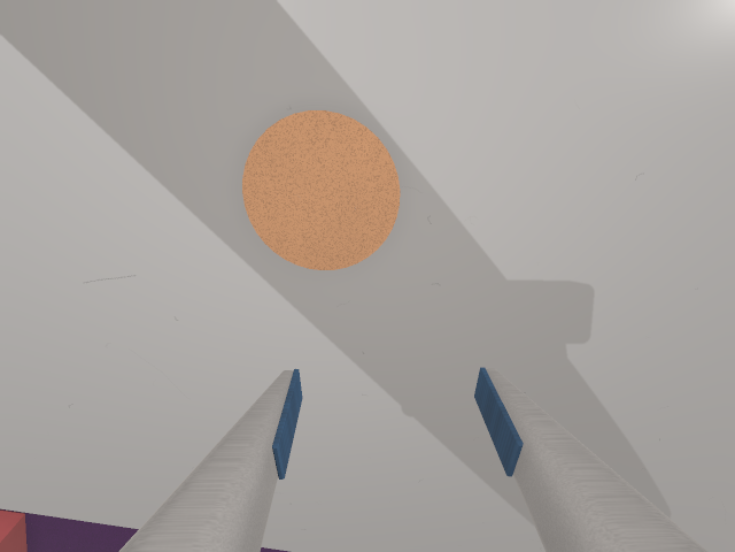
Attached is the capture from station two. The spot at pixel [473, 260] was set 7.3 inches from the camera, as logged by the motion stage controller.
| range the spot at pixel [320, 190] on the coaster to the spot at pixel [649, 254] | 8.1 inches. |
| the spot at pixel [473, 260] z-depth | 7.3 inches. |
